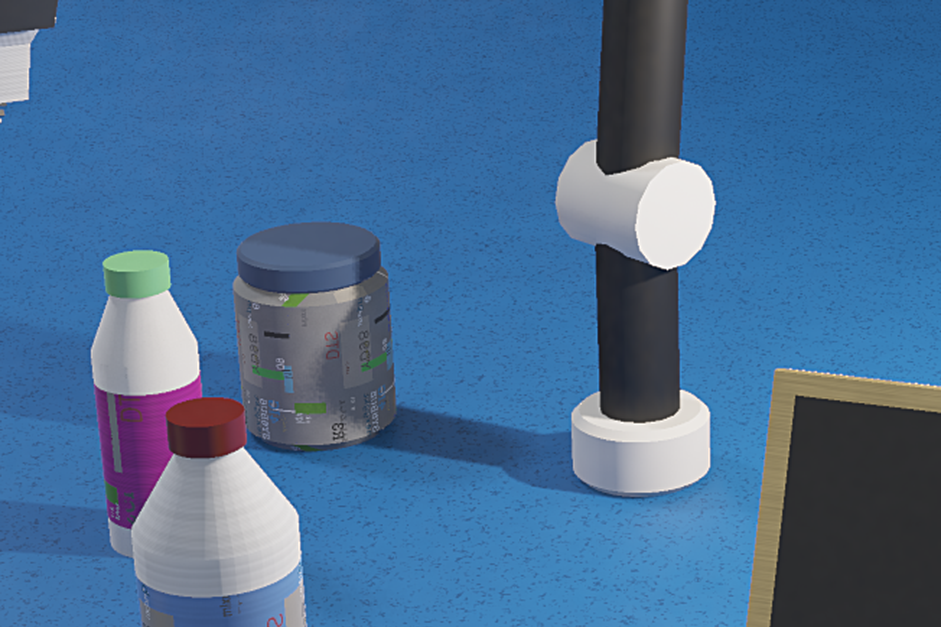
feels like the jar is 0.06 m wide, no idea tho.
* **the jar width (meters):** 0.08
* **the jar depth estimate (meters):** 1.33
